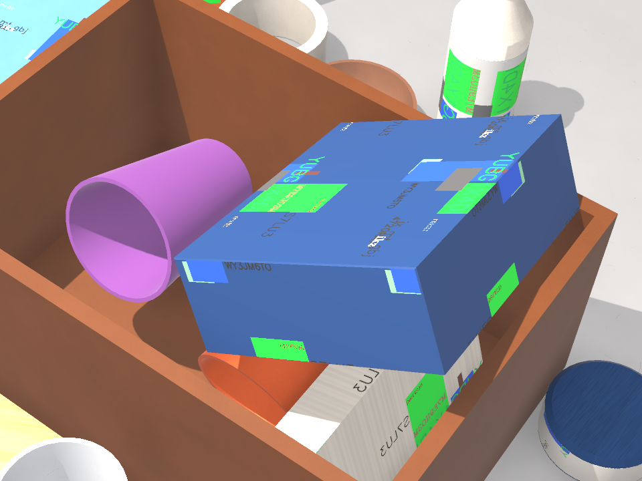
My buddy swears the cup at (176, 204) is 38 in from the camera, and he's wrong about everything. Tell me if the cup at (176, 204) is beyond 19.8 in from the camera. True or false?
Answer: true
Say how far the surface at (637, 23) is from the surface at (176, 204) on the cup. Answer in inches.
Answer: 21.8 in
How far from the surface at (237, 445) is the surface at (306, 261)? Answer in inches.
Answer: 4.4 in
